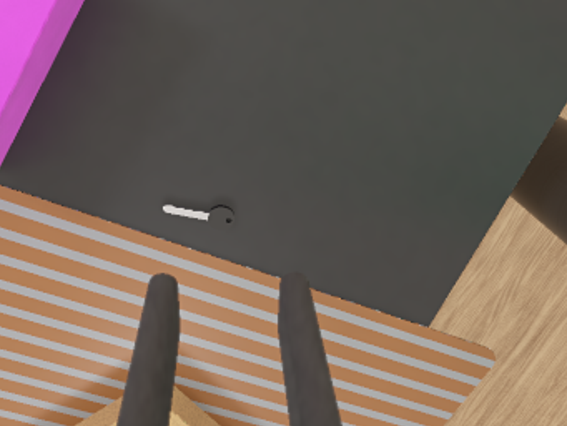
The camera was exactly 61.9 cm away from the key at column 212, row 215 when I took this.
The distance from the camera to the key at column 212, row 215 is 61.9 cm.
